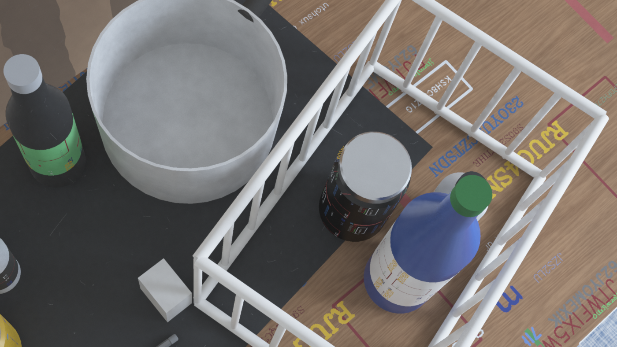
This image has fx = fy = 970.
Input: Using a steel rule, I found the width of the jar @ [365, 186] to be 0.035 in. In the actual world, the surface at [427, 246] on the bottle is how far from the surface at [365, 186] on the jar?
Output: The distance is about 4 in.
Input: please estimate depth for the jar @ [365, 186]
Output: It's about 36 in away.
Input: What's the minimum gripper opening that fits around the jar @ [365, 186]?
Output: I think there's been a mix-up: it looks like 3 in, not 0.035 in.
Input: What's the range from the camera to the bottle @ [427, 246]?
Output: The camera is 33 in from the bottle @ [427, 246].
